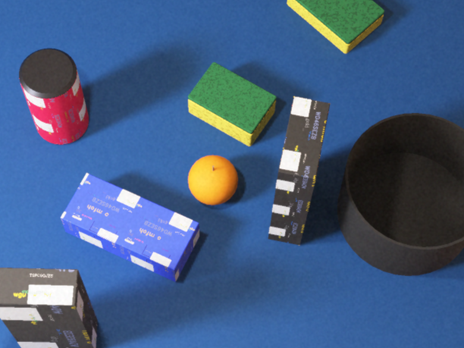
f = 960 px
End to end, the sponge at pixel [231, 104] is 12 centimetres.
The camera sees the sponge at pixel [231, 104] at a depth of 143.5 centimetres.
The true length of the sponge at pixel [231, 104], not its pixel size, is 12 centimetres.
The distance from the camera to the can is 132.2 centimetres.
